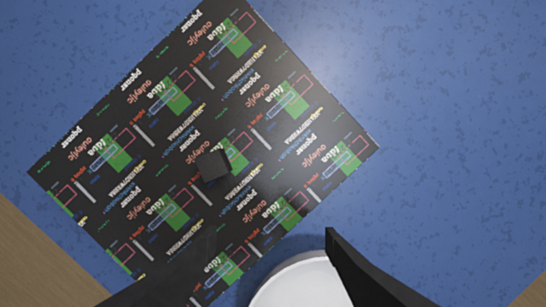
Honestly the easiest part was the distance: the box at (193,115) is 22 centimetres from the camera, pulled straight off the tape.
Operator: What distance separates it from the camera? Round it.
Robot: 22 centimetres
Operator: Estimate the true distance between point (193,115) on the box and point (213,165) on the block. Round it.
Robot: about 6 centimetres
